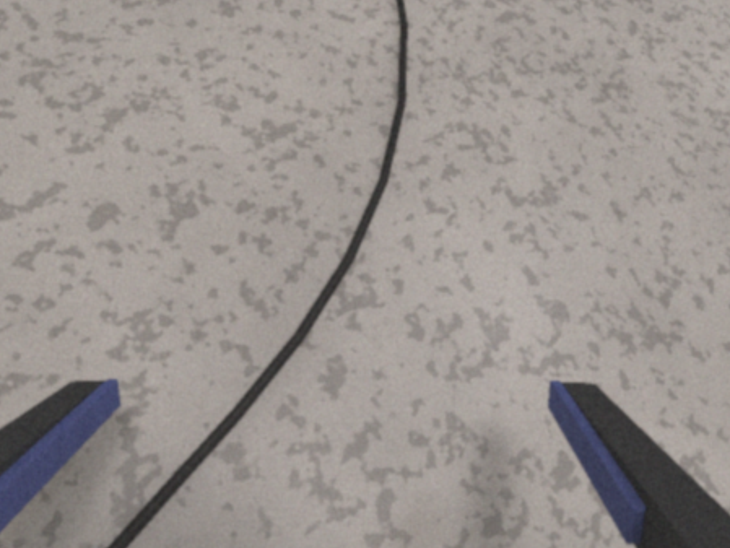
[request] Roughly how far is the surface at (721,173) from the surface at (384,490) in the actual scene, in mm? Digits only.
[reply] 174
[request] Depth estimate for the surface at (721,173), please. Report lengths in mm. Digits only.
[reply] 199
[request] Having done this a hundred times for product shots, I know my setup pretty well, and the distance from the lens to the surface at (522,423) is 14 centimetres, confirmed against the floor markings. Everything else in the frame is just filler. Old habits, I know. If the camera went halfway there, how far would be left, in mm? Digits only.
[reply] 70
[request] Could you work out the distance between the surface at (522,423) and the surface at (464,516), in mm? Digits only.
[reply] 28
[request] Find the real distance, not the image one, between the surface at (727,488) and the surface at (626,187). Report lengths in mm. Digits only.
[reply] 98
